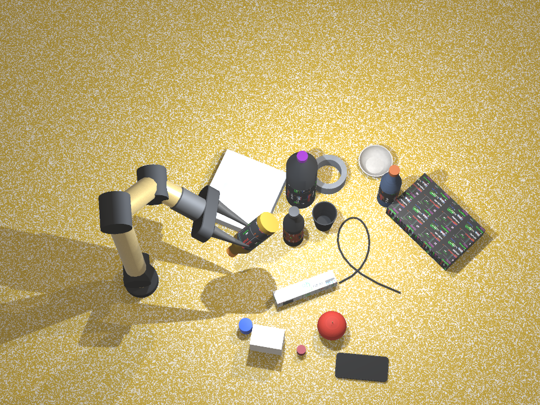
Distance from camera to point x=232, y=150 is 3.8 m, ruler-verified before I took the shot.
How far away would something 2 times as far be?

7.6 m

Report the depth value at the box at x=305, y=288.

3.58 m

